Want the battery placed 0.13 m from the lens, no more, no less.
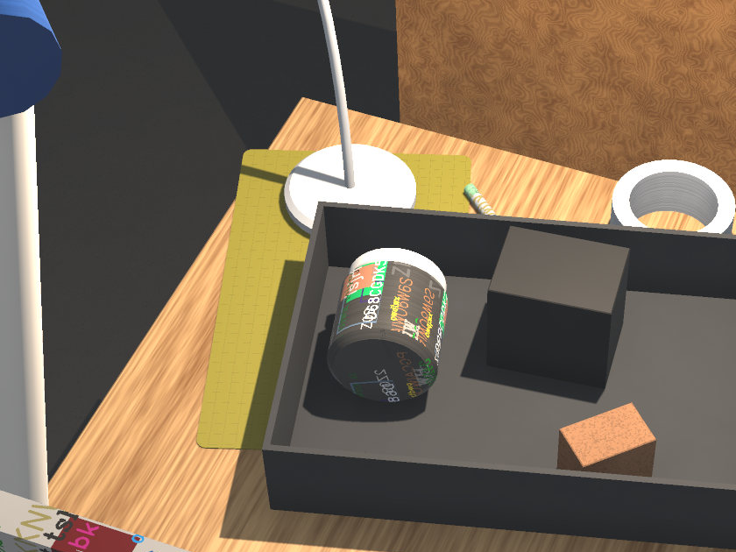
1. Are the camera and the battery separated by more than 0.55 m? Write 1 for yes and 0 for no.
1
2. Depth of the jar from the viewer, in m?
1.42
